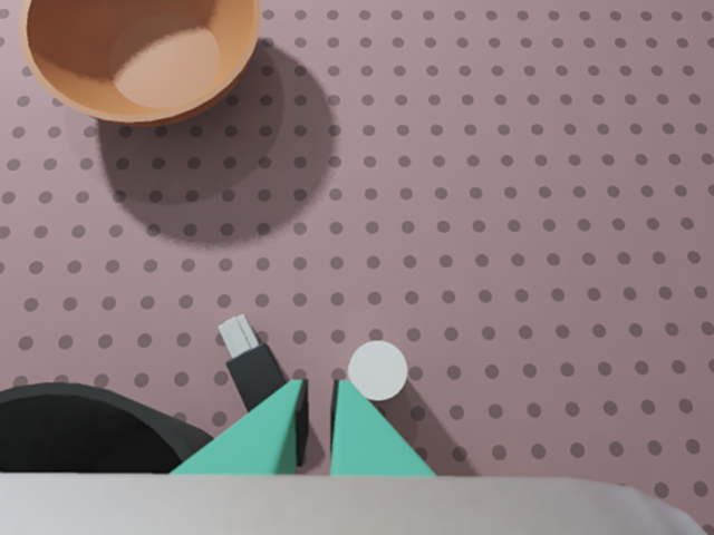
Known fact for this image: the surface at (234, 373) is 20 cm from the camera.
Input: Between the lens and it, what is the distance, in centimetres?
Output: 20
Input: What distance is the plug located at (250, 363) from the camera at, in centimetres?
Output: 20.1
